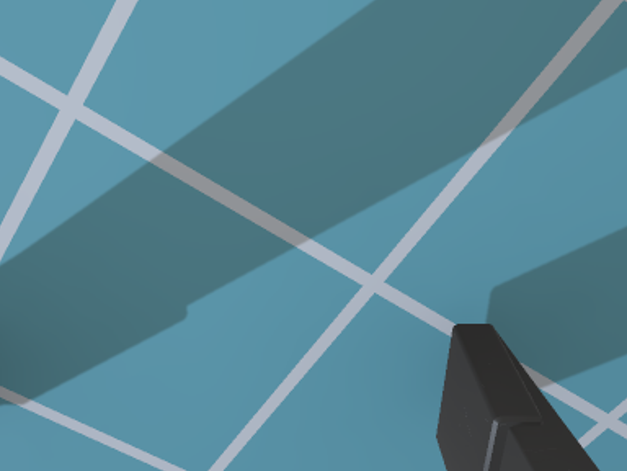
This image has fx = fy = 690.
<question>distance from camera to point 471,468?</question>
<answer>Around 10.6 cm.</answer>
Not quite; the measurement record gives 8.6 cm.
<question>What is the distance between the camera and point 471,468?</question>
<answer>8.6 cm.</answer>
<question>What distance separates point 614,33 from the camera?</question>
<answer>Depth: 8.3 cm.</answer>
